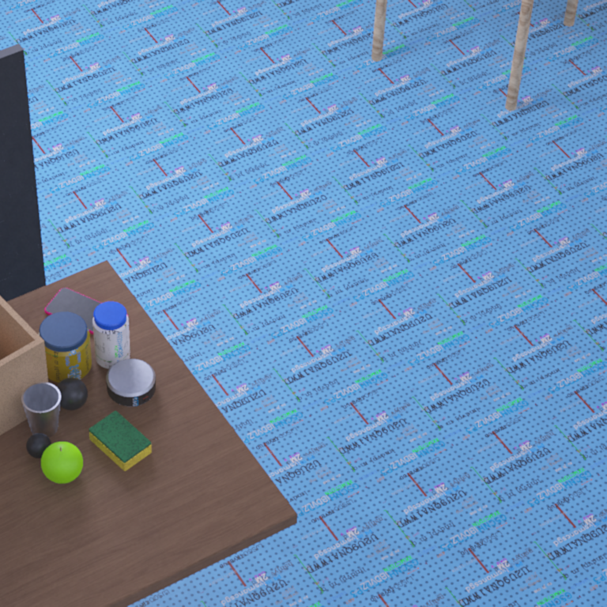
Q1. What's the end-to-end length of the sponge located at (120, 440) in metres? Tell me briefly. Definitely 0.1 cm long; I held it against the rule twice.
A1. Roughly 0.1m. The 0.1 cm figure must have the wrong number or unit.

